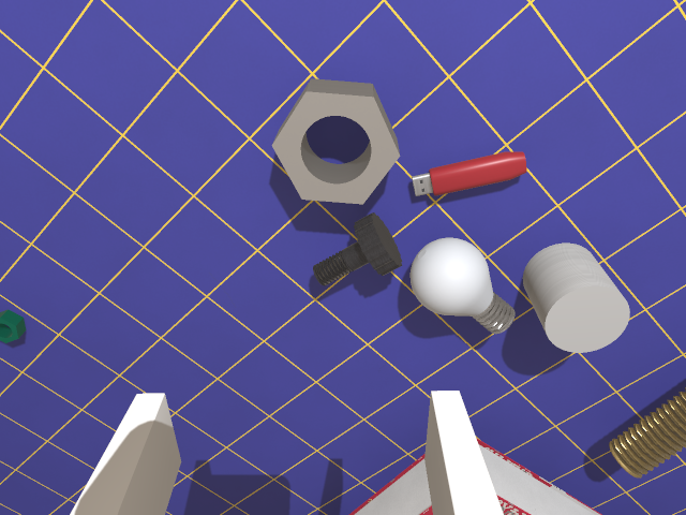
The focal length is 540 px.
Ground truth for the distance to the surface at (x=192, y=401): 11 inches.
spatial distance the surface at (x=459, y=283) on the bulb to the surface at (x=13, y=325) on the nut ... 8 inches.
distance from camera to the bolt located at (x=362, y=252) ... 8 inches.
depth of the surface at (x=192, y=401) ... 11 inches.
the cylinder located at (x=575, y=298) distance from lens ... 8 inches.
